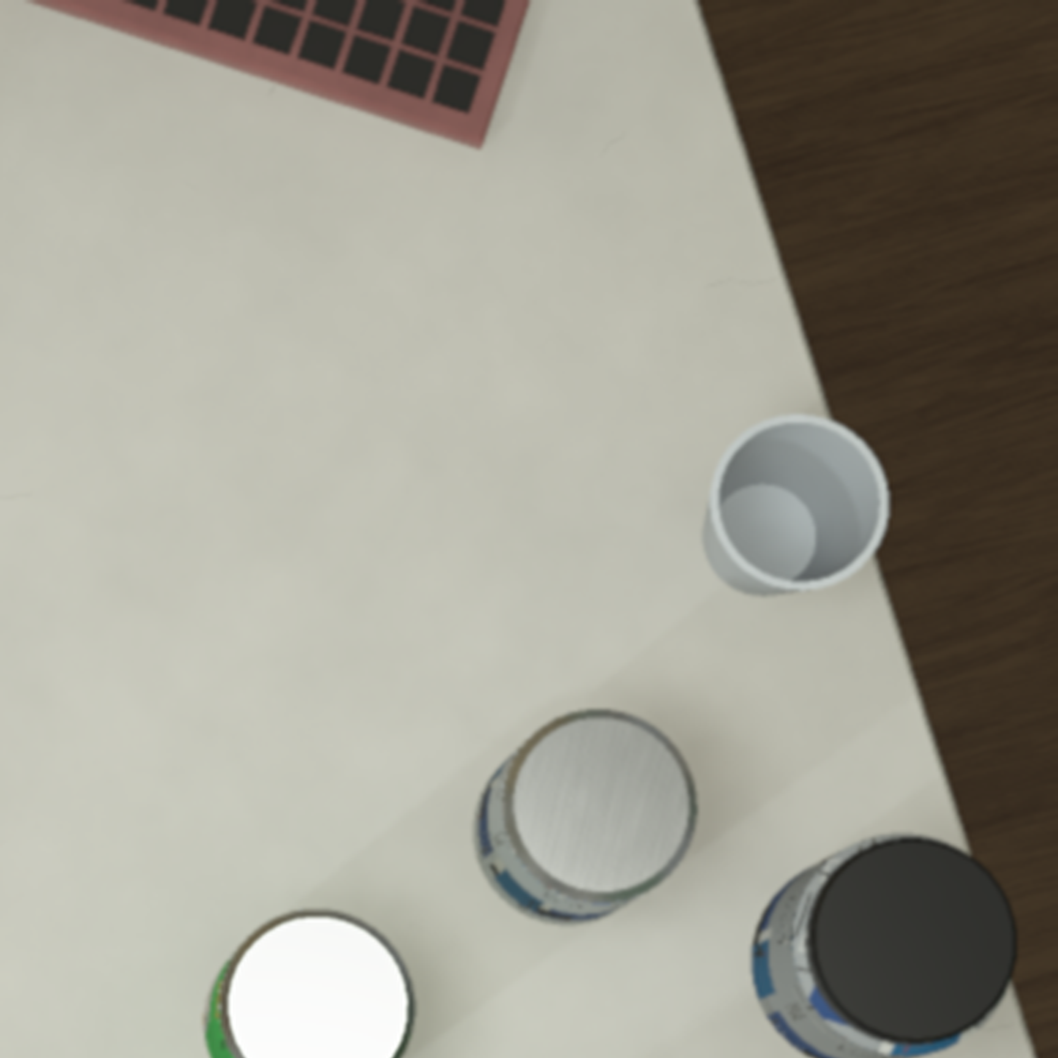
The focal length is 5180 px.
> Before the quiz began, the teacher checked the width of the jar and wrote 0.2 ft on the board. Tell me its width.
0.2 ft, going by the figure you gave.
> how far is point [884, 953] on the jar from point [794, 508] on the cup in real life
It comes to 0.5 ft.
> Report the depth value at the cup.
It's 5.1 ft away.
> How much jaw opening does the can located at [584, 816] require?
0.2 ft wide.
